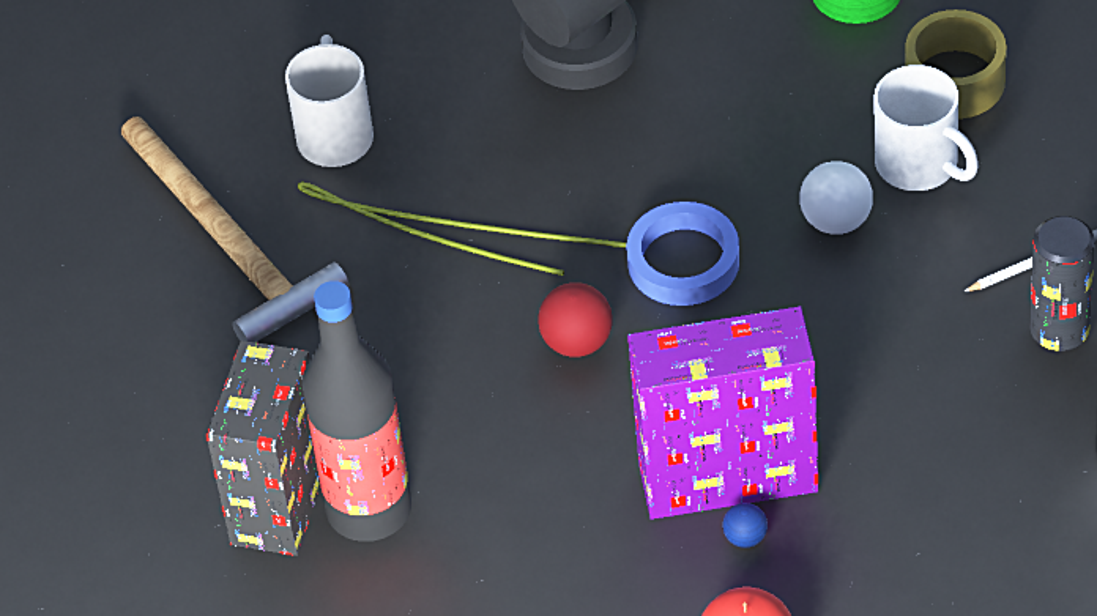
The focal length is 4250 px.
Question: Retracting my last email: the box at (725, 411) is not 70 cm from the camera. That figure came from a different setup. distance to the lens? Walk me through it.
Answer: Actual span ≈ 15.3 cm
Endpoints: (636, 427), (813, 398)
Span in pixels = sqrt((813 - 636)^2 + (427 - 398)^2) = 179 px
Distance = focal length * actual span / span in pixels = 4250 * 15.3 / 179 = 363.3 cm
